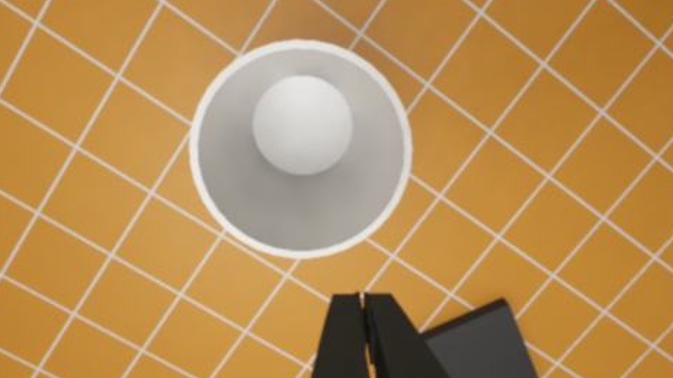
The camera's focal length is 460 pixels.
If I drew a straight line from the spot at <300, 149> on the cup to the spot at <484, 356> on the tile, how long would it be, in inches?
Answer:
7.3 in
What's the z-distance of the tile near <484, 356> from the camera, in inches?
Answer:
12.3 in
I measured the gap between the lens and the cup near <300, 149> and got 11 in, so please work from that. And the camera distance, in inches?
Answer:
11 in
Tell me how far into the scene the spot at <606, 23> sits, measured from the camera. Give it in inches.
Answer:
10.8 in
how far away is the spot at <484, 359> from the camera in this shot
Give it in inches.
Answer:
12.7 in
